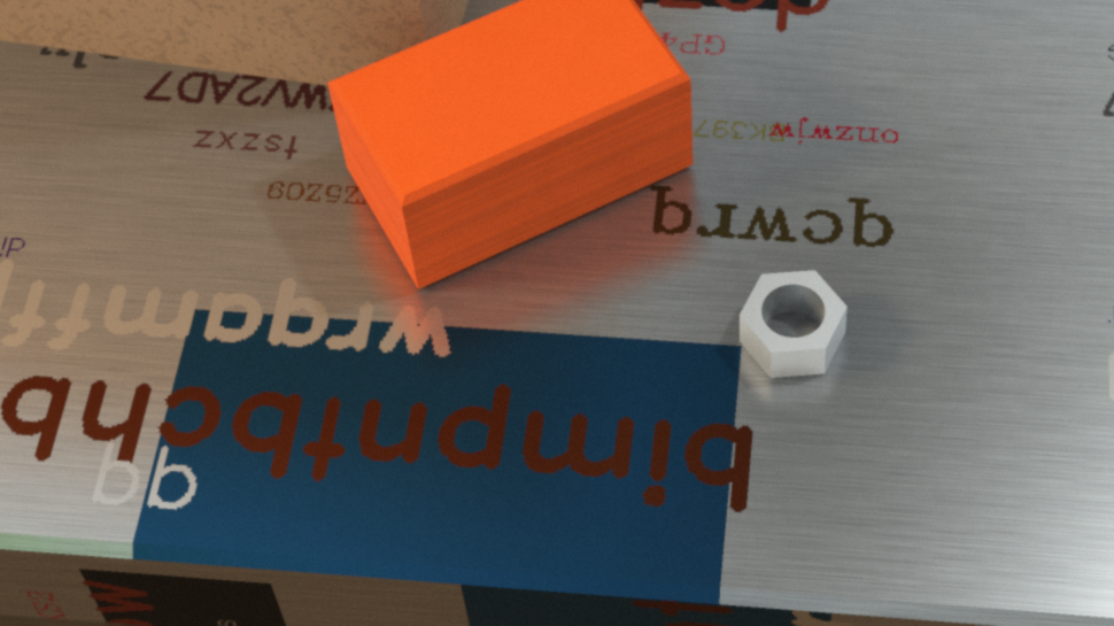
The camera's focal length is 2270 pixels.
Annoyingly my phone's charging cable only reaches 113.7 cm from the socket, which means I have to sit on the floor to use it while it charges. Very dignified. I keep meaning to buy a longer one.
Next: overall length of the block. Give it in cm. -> ~6.1 cm
